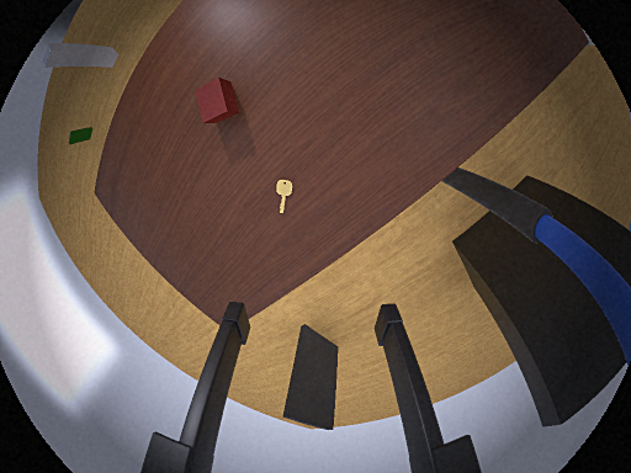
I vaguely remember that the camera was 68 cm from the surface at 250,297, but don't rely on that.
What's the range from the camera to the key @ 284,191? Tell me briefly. Maybe 33.9 cm.
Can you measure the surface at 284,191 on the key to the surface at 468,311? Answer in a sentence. My estimate is 203.1 cm.
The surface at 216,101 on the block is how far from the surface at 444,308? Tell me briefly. Straight line: 196.3 cm.
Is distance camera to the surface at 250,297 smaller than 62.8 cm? Yep.
